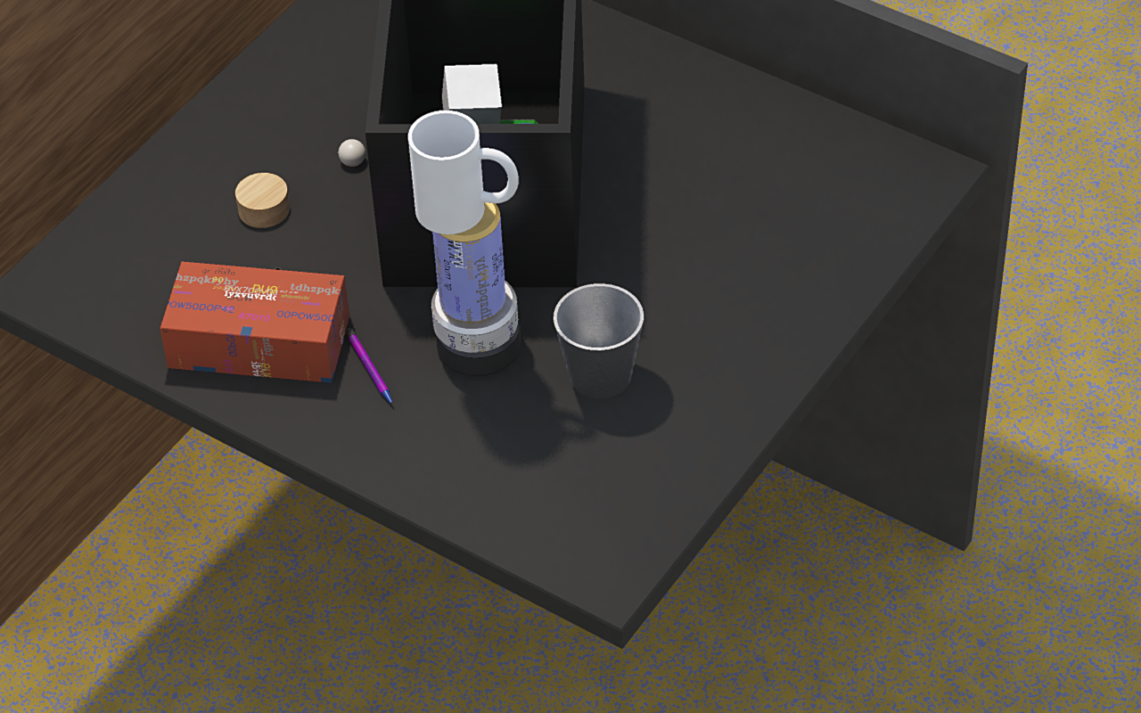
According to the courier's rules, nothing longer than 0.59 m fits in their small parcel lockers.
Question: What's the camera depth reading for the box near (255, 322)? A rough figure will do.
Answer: 2.9 m

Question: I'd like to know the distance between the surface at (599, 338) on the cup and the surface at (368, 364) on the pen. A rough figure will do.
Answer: 0.2 m

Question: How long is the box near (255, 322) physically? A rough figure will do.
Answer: 0.2 m

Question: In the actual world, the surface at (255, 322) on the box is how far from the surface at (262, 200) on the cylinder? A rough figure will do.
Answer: 0.2 m

